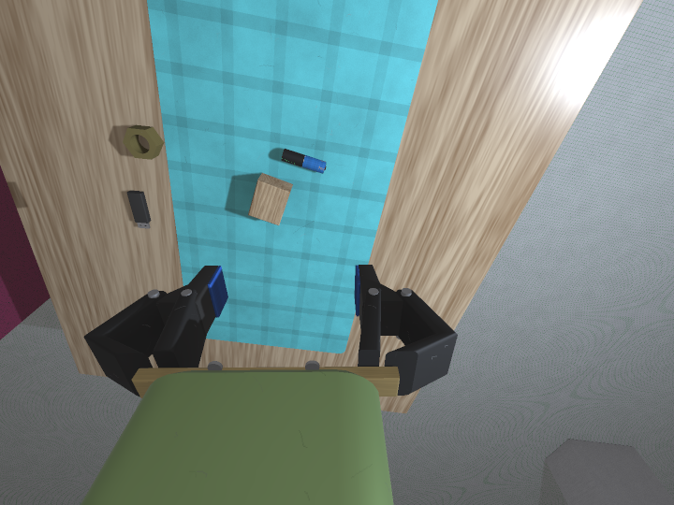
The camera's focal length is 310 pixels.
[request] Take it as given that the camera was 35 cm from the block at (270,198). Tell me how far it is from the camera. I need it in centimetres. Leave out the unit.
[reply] 35
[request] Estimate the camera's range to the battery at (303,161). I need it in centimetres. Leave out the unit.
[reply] 34.1
